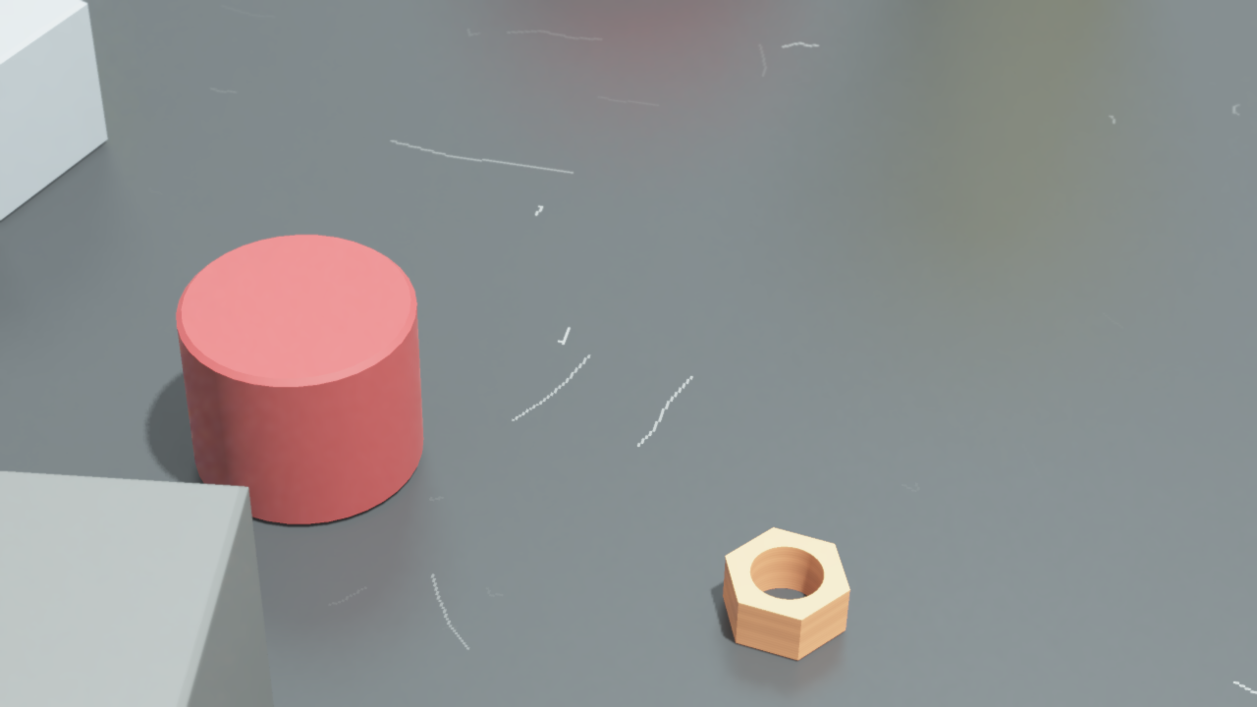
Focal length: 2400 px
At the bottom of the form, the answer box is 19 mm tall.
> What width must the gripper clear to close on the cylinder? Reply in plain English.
The width across the cylinder works out to 34 mm.
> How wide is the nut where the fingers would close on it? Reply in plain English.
The physical width of the nut comes out to 18 mm.
